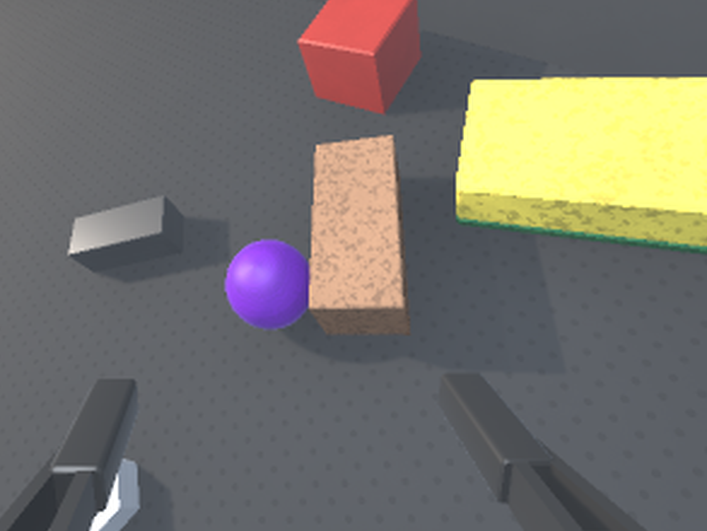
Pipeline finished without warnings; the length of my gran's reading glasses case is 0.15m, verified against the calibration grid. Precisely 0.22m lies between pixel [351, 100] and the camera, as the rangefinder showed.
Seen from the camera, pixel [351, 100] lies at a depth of 0.22m.
